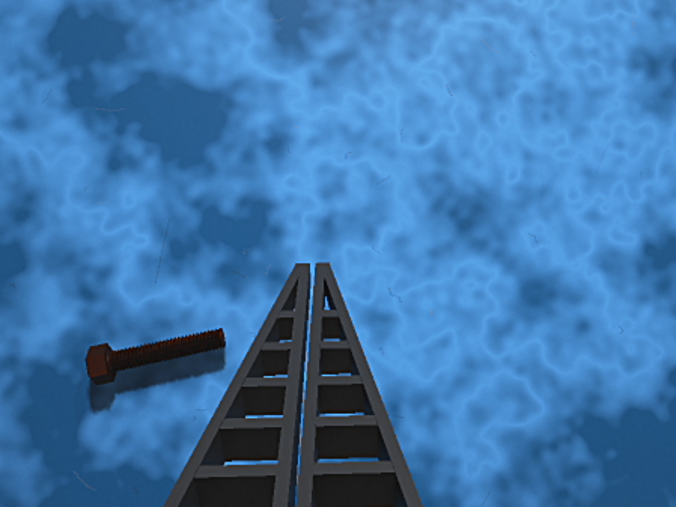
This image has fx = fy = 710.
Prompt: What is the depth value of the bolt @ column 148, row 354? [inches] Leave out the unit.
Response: 7.8

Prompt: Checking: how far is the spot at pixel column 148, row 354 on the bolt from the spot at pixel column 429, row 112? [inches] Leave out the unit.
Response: 4.2

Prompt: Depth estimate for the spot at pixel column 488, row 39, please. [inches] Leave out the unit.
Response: 8.4

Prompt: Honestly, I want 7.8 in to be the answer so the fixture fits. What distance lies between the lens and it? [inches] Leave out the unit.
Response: 8.4

